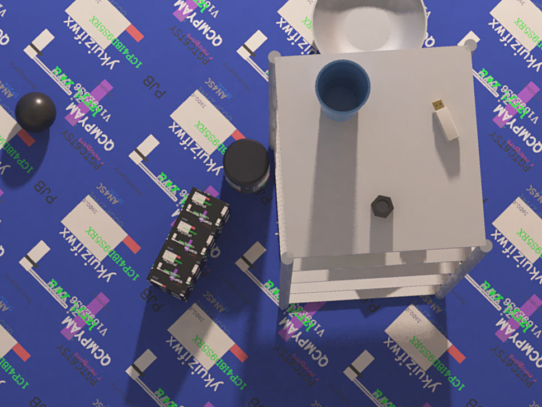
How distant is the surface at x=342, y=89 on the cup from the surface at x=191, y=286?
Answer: 0.7 m.
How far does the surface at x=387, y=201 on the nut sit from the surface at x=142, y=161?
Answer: 0.79 m.
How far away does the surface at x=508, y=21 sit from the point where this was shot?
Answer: 3.18 m.
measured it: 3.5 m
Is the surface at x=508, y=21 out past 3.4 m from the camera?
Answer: Yes.
